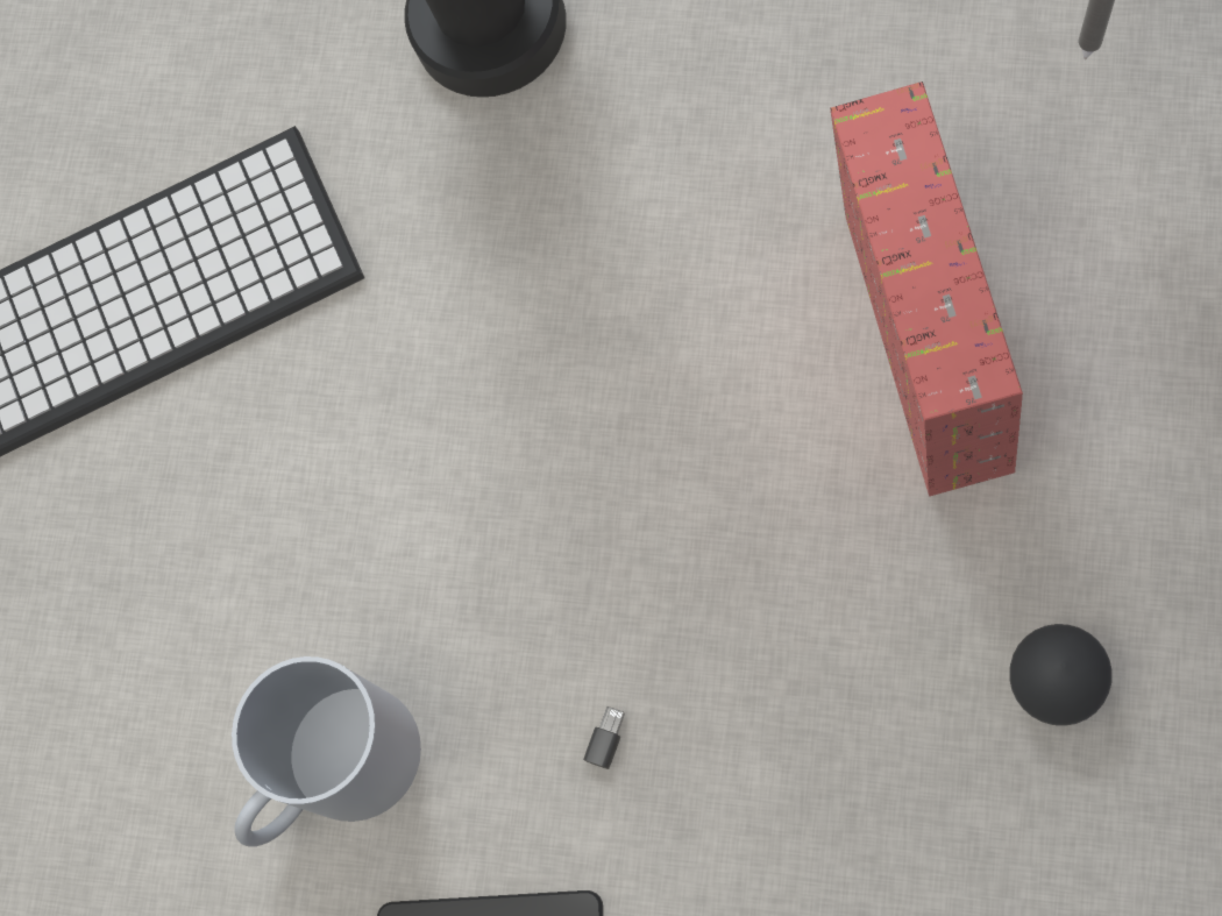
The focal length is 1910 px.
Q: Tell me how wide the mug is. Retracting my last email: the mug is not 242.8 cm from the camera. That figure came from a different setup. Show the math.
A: Distance from the camera ≈ 119.7 cm
Endpoints: (236, 761), (413, 718)
Size in pixels = √((413 - 236)² + (761 - 718)²) = 182 px
True size = distance from the camera · size in pixels / focal length = 119.7 · 182 / 1910 = 11.4 cm
